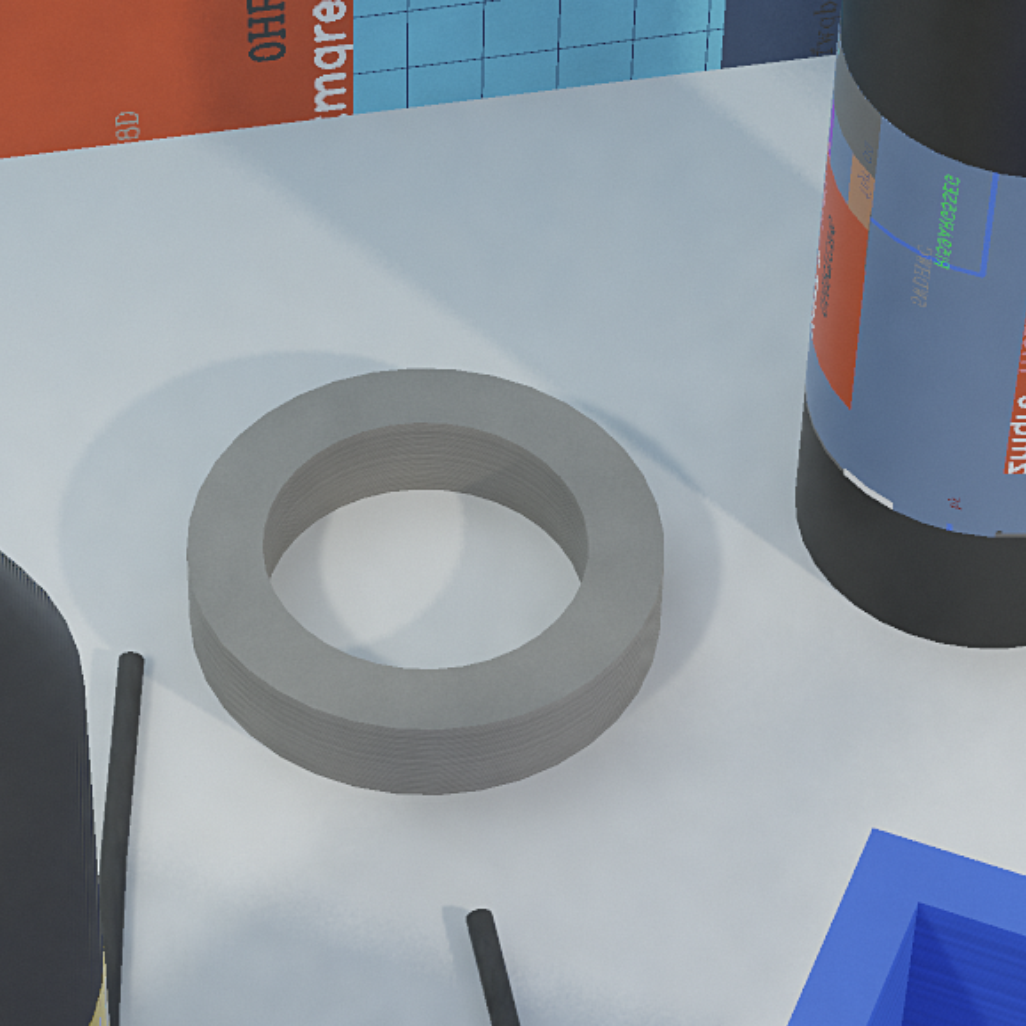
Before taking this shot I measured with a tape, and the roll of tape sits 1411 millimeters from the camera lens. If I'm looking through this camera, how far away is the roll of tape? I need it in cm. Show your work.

Depth ≈ 141.1 cm (as stated)
Answer: 141.1 cm
